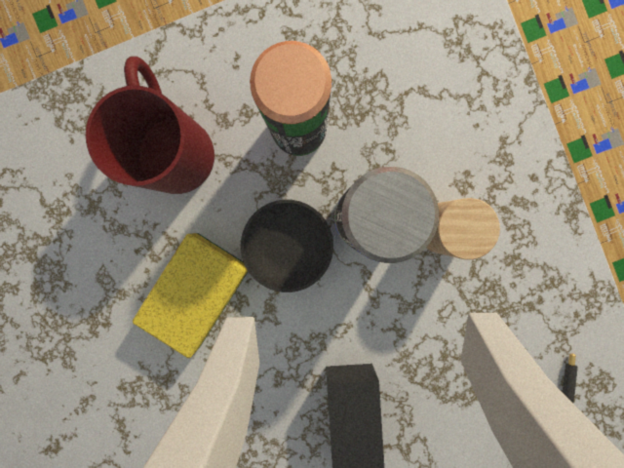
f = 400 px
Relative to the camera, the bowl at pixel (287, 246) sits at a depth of 15 in.
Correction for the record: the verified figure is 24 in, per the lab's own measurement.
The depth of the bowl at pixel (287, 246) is 24 in.
